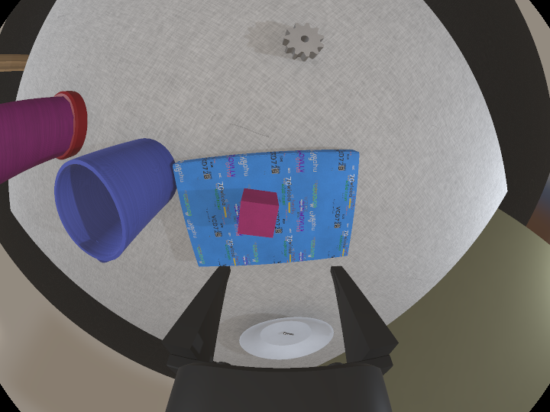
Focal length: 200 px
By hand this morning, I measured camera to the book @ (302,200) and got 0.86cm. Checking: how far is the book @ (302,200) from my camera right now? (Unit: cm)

0.86cm can't be right. It looks like about 19.9cm.

